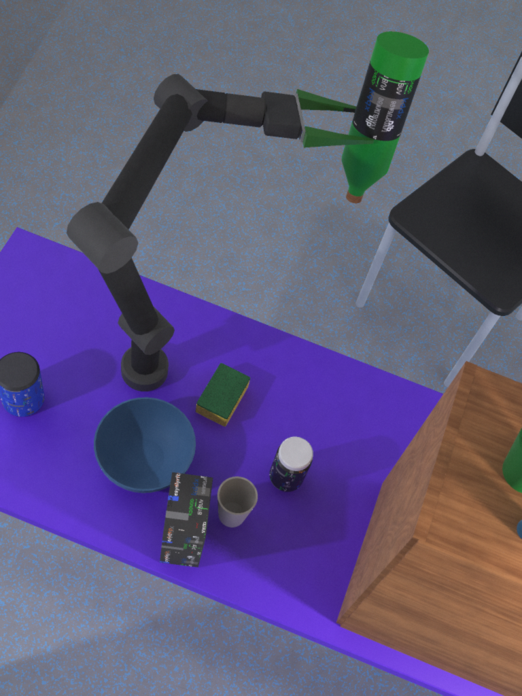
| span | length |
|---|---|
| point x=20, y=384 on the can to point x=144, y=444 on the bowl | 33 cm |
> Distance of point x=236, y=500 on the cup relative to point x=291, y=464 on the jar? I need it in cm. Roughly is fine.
around 18 cm
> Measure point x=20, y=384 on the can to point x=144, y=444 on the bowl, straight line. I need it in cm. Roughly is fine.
33 cm
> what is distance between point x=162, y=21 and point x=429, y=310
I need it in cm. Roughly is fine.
around 211 cm
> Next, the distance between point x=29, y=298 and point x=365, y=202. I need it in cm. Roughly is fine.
around 231 cm
